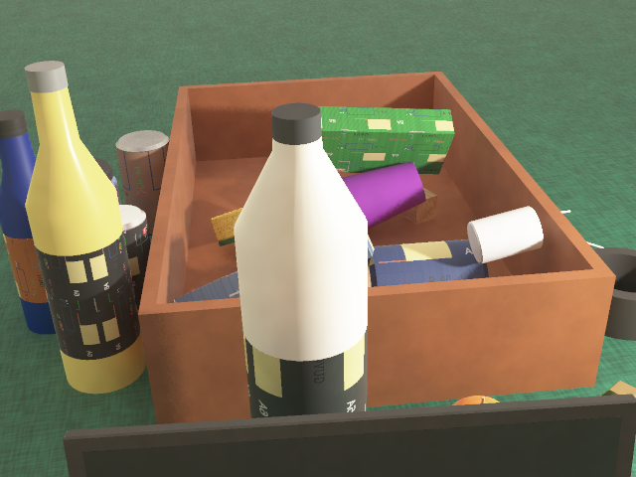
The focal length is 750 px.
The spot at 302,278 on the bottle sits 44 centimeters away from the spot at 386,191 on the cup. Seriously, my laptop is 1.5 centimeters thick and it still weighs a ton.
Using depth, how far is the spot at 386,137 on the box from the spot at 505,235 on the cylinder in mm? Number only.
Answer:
231
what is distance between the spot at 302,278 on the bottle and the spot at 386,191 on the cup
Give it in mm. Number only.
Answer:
440
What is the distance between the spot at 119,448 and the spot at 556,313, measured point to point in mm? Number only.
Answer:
388
